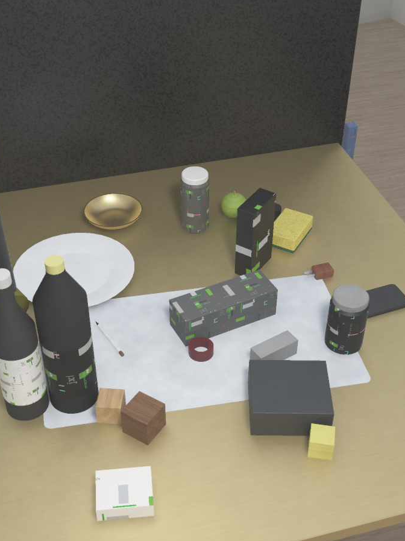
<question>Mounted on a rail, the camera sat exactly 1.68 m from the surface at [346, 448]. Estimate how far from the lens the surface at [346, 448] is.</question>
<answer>1.68 m</answer>
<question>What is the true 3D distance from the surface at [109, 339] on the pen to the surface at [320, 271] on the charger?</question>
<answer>0.61 m</answer>
